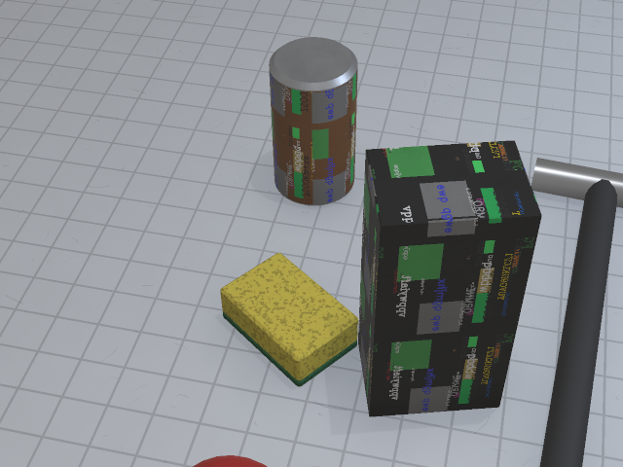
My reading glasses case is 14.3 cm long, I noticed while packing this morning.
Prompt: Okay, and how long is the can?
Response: 13.3 cm

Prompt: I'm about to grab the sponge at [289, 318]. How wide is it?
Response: 6.1 cm

